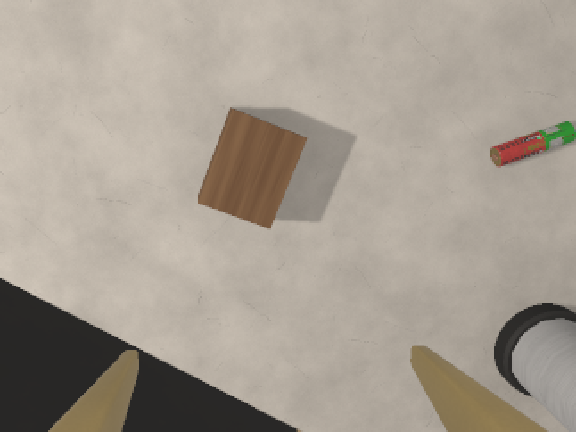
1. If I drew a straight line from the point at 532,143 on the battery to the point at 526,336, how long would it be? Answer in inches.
6.8 inches.
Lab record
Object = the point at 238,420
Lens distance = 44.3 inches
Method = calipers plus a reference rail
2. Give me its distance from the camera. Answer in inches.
44.3 inches.
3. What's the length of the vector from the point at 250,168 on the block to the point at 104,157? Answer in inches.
4.9 inches.
